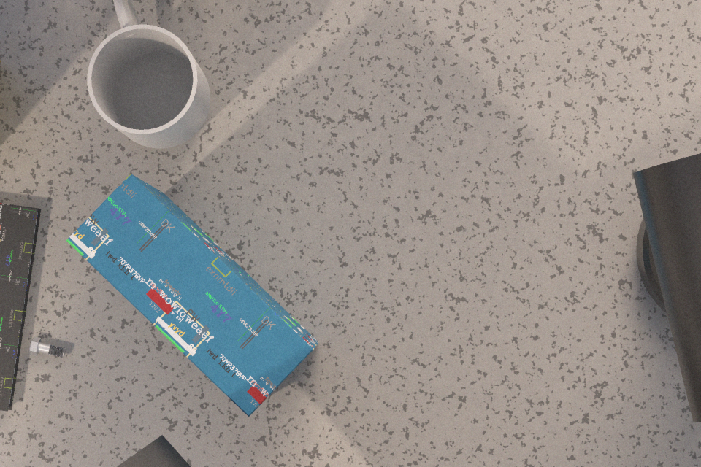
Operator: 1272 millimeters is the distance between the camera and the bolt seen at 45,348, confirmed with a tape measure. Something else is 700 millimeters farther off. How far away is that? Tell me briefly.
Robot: That would be 1972 millimeters.
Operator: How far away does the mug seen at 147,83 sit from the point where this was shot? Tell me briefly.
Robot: 1286 millimeters from the camera.
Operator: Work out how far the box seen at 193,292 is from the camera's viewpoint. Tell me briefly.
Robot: The depth is 1088 millimeters.
